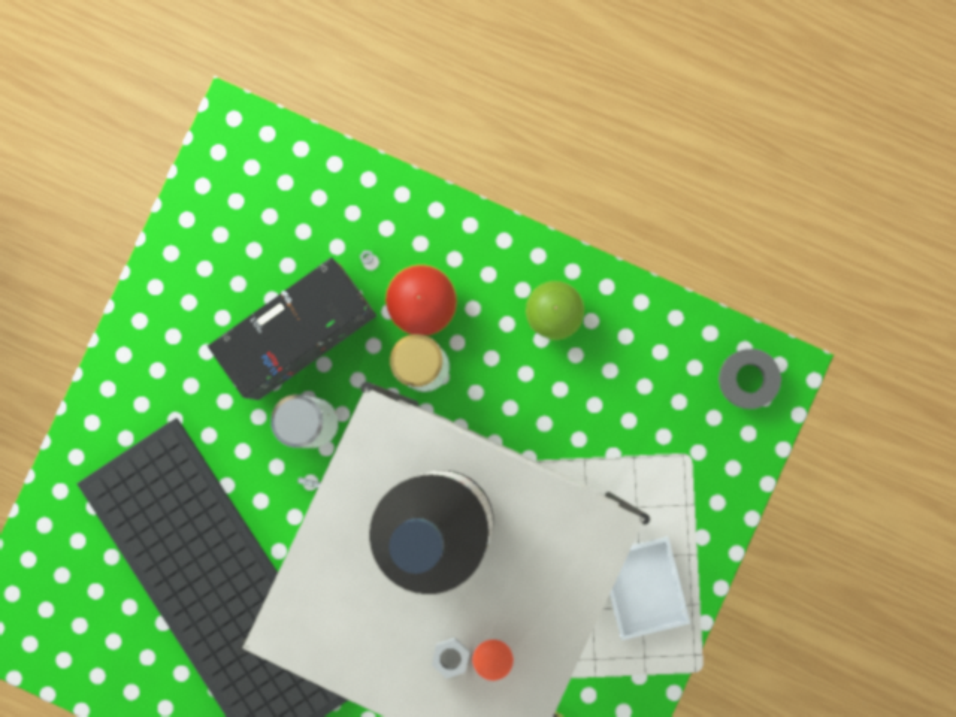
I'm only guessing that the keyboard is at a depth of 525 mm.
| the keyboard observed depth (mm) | 1699 |
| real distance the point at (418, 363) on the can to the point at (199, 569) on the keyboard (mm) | 347 |
